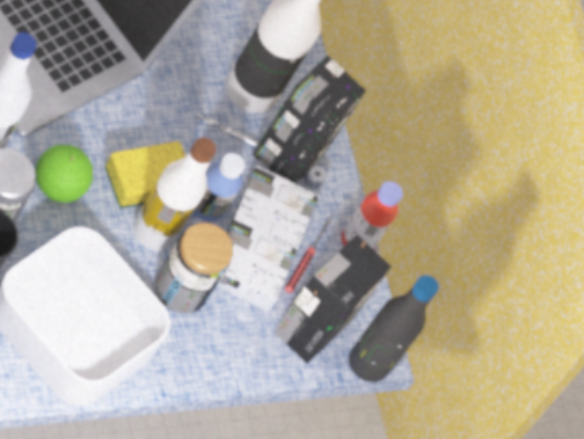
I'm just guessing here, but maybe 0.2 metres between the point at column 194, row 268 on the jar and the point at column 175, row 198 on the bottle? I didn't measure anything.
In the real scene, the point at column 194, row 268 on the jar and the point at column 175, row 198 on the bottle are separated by 0.1 metres, point to point.
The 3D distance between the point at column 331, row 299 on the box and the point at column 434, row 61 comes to 0.7 metres.
